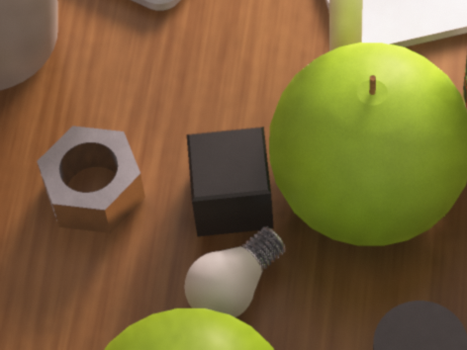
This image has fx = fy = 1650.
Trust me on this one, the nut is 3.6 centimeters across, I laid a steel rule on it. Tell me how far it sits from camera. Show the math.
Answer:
True size: about 3.6 cm, as given
Endpoints: (47, 195), (136, 163)
Apparent size = sqrt((136 - 47)^2 + (195 - 163)^2) = 95 px
Distance from the camera = focal length * true size / apparent size = 1650 * 3.6 / 95 = 62.5 cm
